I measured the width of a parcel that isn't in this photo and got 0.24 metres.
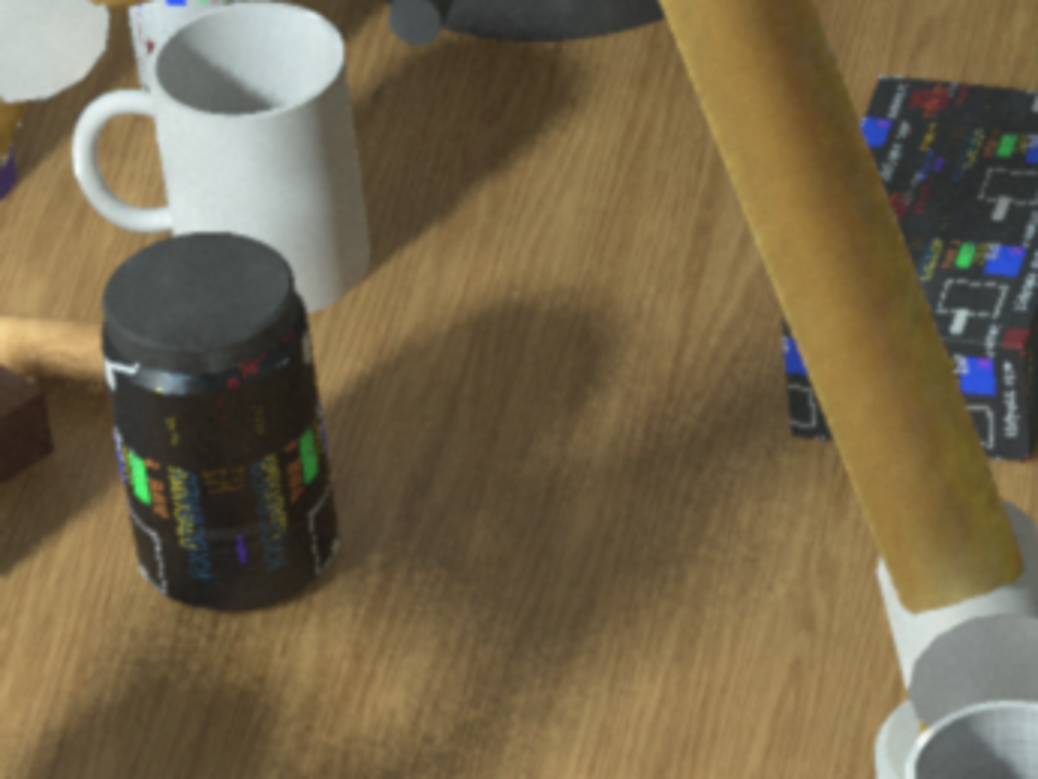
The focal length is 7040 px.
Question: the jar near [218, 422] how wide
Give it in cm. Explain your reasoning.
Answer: Distance from the camera: about 273.1 cm
Edge pixels: (119, 438), (321, 404)
Apparent span = sqrt((321 - 119)^2 + (438 - 404)^2) = 205 px
True span = distance from the camera * apparent span / focal length = 273.1 * 205 / 7040 = 8.0 cm
